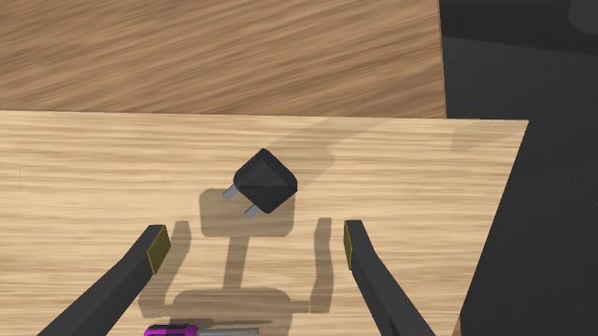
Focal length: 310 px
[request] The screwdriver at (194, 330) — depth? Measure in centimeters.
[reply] 29.6 cm
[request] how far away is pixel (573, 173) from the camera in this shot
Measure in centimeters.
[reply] 125.6 cm
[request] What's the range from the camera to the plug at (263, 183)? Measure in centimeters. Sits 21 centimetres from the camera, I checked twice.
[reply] 21 cm
